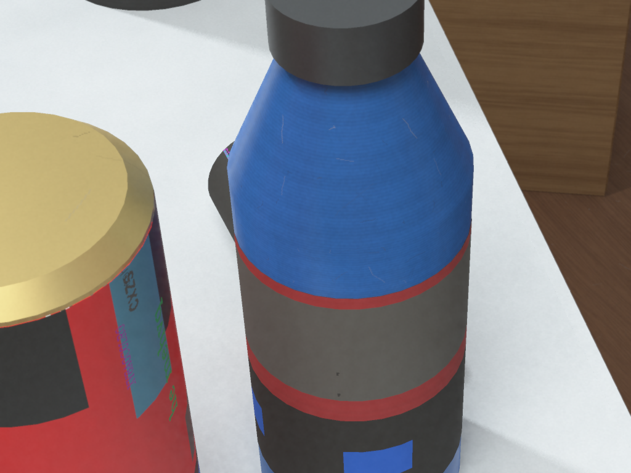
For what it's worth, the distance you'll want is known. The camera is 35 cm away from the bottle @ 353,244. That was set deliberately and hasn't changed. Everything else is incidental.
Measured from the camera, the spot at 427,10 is 64.2 cm away.
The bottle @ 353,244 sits 35 cm from the camera.
